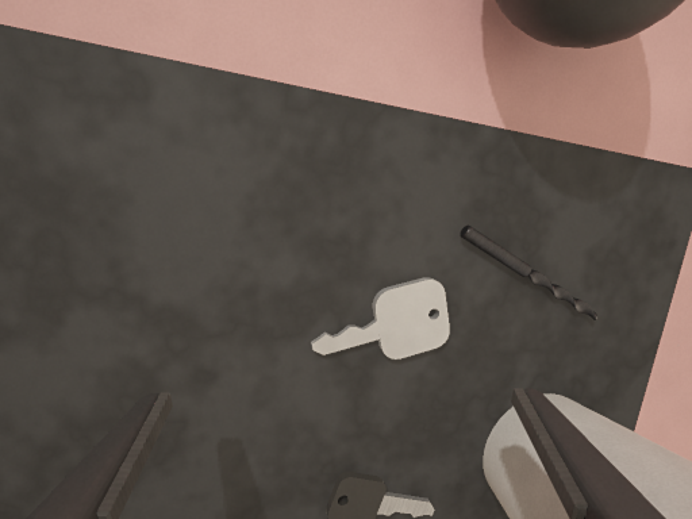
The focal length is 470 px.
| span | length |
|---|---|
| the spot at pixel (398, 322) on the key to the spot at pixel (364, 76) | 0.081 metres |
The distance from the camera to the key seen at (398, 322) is 0.161 metres.
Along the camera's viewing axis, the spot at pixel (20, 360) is 0.136 metres out.
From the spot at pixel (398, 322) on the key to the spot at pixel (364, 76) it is 0.081 metres.
